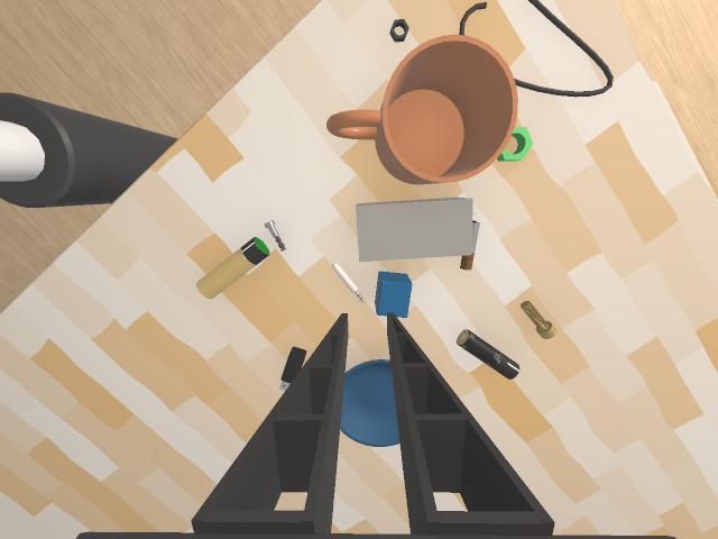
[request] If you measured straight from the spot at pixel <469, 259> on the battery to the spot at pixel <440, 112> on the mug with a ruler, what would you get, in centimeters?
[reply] approx. 12.9 centimeters
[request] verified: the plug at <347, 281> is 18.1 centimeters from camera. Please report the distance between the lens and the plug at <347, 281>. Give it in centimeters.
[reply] 18.1 centimeters
